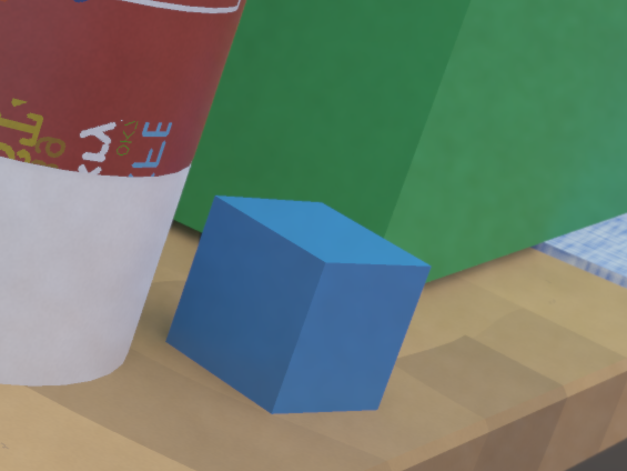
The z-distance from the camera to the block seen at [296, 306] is 40.9 cm.
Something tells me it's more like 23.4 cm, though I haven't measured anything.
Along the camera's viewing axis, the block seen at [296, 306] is 40.9 cm out.
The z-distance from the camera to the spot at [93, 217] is 37.7 cm.
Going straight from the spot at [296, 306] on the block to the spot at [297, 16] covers 10.1 cm.
